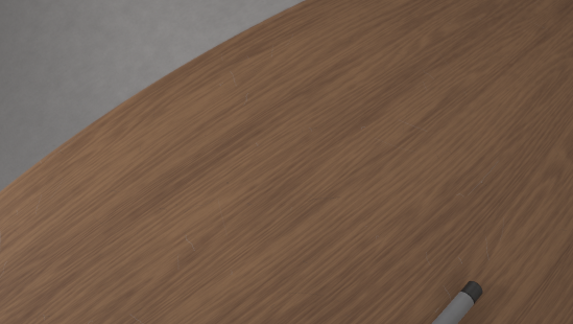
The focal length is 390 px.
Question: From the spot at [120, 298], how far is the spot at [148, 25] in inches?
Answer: A string stretched from the spot at [120, 298] to the spot at [148, 25] would measure 55 inches.

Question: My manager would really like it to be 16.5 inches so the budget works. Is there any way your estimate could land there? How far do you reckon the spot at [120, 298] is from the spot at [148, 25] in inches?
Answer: Measured point to point, the spot at [120, 298] and the spot at [148, 25] are 55 inches apart.

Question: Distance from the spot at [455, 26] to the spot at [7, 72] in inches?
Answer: Measured in 3D, the distance from the spot at [7, 72] to the spot at [455, 26] is 66.9 inches.

